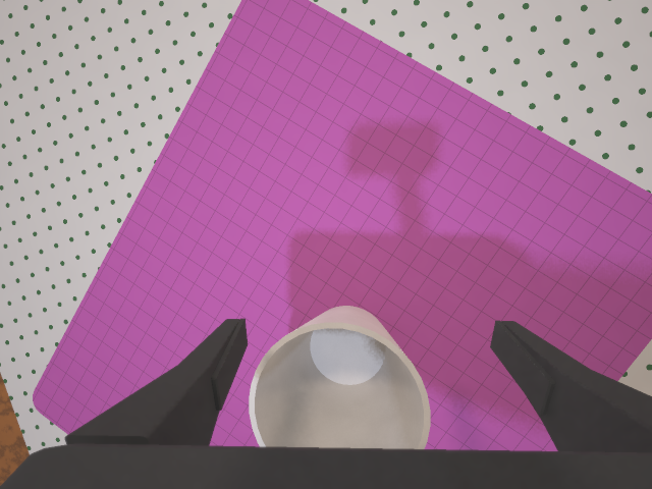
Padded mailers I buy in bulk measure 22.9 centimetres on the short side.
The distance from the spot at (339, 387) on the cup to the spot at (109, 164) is 26 centimetres.
